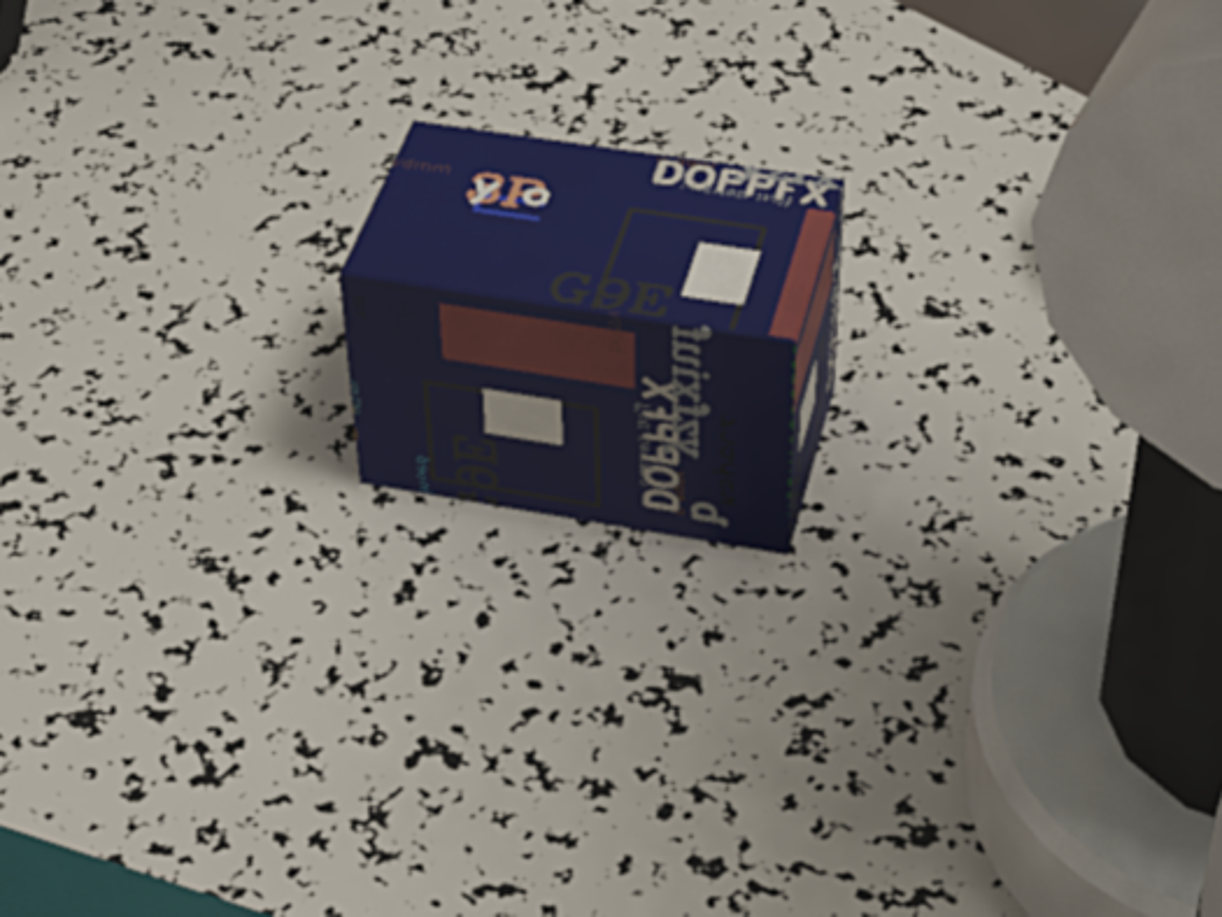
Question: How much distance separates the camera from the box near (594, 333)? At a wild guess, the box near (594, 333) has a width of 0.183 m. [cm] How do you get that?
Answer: Physical size ≈ 13.3 cm
Edges: (343, 299), (834, 370)
Apparent size = √((834 − 343)² + (370 − 299)²) = 496 px
Focal length ≈ 2900 px
Depth = focal length × physical size / apparent size = 2900 × 13.3 / 496 = 77.8 cm
